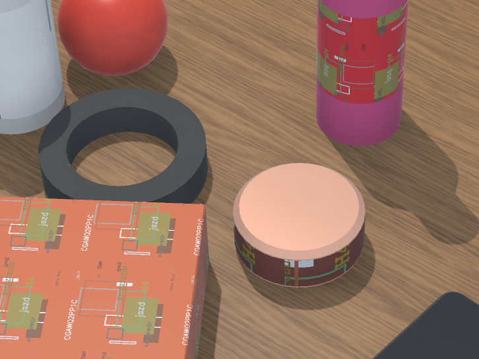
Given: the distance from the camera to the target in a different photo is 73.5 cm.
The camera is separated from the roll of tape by 110.6 cm.
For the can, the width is 8.3 cm.
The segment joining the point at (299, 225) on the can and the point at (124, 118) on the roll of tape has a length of 17.3 cm.
